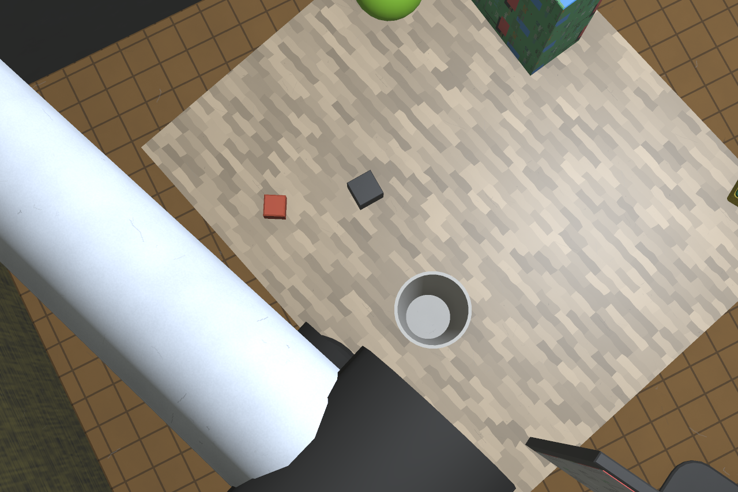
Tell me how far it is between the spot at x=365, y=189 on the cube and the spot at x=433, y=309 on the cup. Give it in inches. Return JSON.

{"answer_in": 5.3}

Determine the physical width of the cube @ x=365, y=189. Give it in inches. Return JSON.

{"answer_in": 1.1}

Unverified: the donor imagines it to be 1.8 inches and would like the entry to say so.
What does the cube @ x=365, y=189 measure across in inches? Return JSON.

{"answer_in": 1.1}

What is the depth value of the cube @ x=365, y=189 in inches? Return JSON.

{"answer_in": 45.8}

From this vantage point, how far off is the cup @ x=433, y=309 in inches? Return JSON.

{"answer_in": 46.1}

